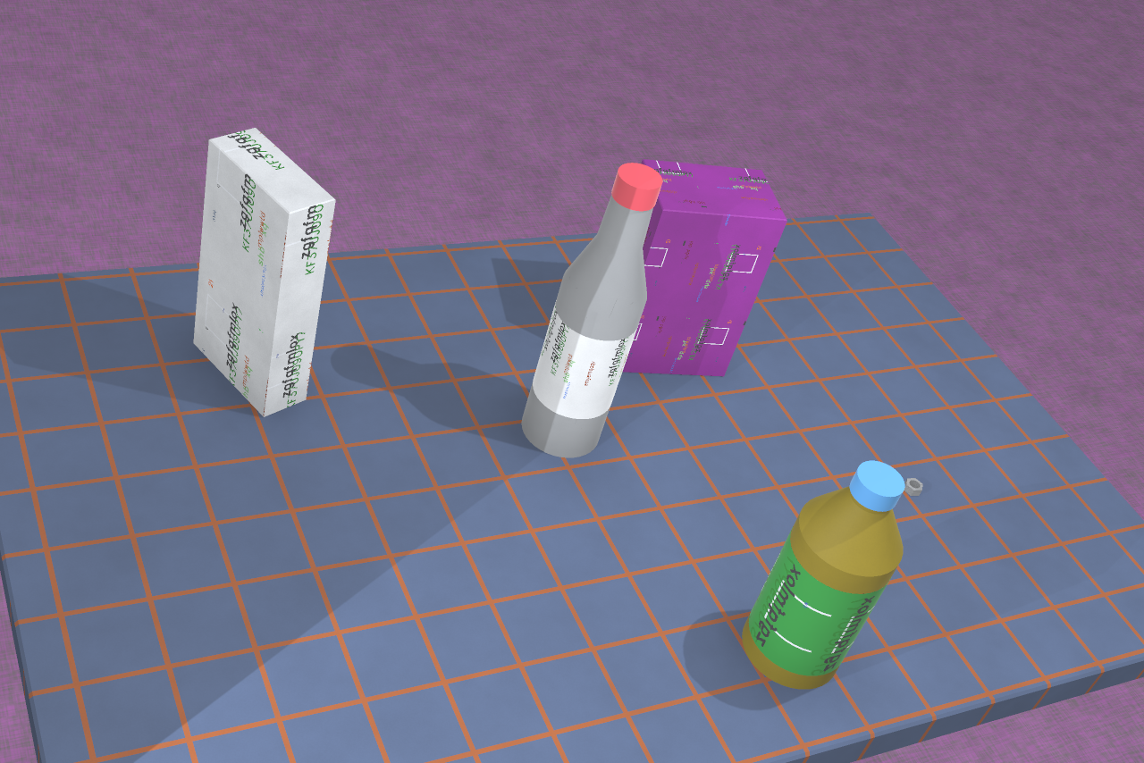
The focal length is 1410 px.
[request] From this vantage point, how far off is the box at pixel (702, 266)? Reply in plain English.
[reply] The camera sees the box at pixel (702, 266) at a depth of 1068 millimetres.
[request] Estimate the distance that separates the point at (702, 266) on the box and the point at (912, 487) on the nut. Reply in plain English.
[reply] A straight line from the point at (702, 266) on the box to the point at (912, 487) on the nut would be 239 millimetres long.
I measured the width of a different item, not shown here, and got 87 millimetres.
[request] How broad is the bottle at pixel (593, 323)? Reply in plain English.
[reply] The bottle at pixel (593, 323) has a width of 58 millimetres.
